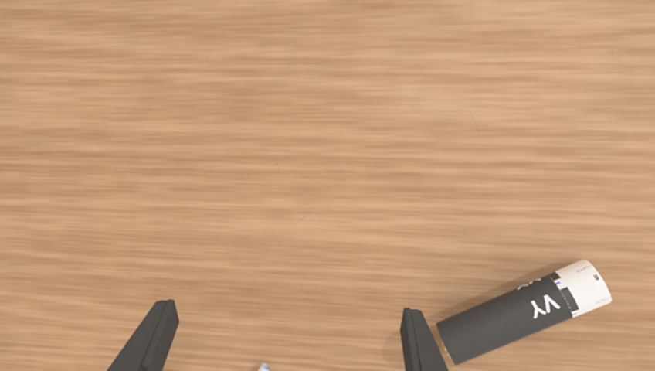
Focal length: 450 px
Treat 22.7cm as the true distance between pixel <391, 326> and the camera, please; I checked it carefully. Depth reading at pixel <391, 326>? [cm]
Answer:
22.7
